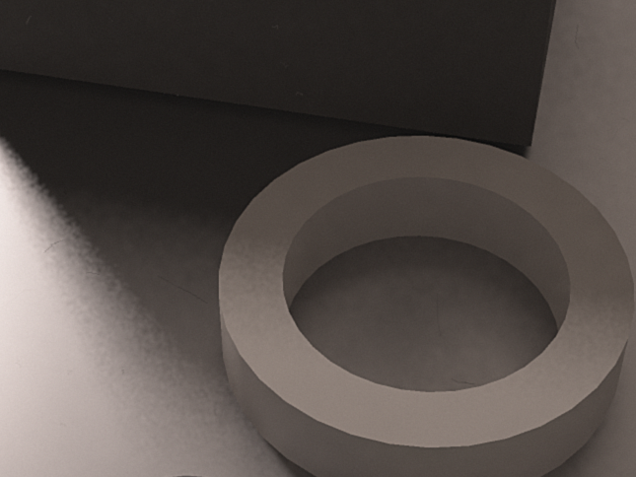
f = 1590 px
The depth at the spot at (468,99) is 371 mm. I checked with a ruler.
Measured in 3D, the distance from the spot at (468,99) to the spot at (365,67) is 25 mm.
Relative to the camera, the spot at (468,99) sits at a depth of 371 mm.
